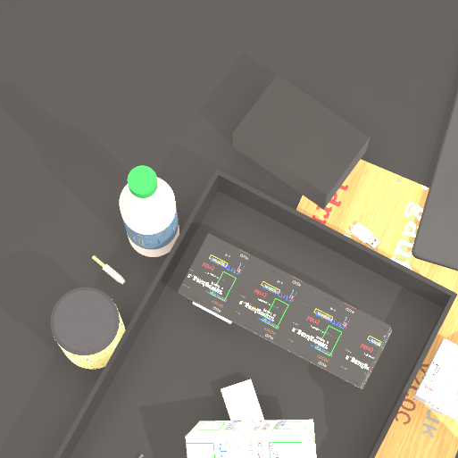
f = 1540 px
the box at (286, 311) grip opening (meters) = 0.07
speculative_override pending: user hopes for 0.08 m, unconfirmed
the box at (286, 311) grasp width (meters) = 0.07
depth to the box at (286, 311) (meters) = 1.65
